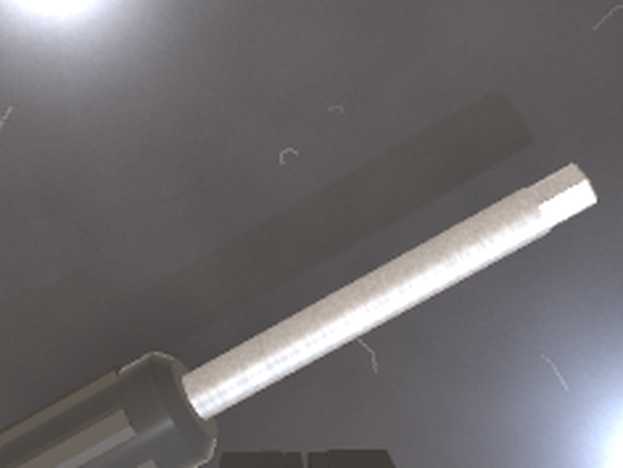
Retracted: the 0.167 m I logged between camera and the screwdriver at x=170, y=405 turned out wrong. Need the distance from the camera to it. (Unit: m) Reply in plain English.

I'd say 0.174 m.

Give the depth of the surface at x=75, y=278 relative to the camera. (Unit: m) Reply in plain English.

0.187 m or so.

